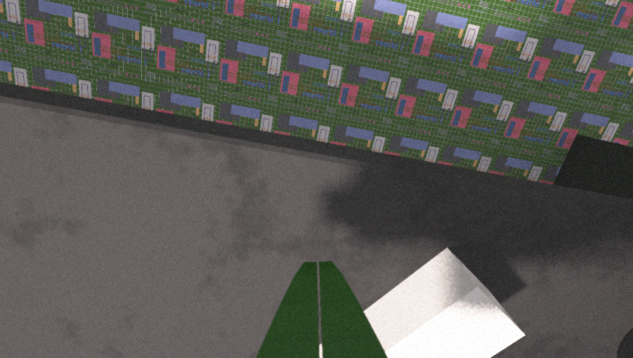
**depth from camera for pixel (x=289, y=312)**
approximately 85mm

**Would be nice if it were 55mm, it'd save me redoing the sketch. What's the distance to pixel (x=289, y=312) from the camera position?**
approximately 85mm

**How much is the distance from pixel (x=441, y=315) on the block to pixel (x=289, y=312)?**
approximately 70mm

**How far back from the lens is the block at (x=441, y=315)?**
approximately 121mm

